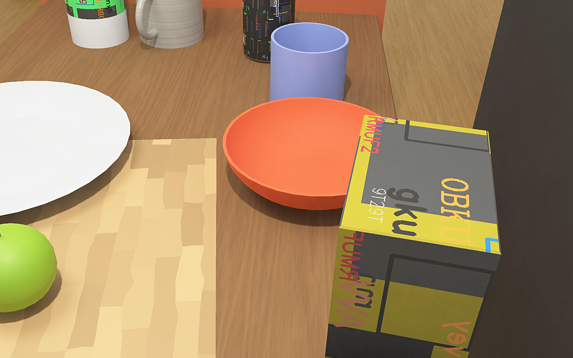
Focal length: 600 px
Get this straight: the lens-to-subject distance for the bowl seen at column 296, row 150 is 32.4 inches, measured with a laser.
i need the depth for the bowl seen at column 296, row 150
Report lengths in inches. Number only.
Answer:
32.4
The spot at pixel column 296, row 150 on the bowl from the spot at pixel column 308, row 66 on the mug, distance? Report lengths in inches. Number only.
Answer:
4.9
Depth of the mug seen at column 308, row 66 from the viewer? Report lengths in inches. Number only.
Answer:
33.6
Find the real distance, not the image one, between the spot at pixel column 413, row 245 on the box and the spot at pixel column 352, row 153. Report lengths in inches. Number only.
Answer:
19.5
